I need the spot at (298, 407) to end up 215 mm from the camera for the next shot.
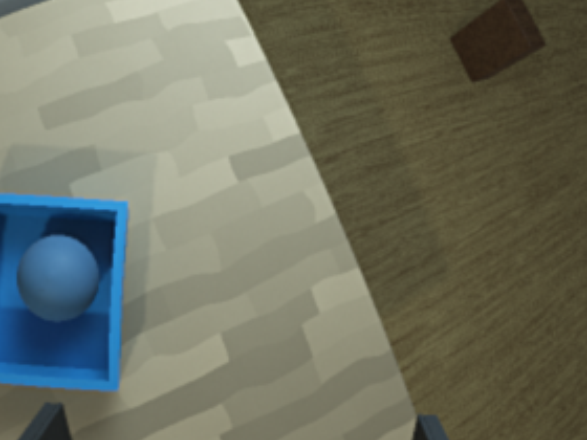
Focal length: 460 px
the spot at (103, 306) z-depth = 371 mm
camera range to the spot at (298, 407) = 417 mm
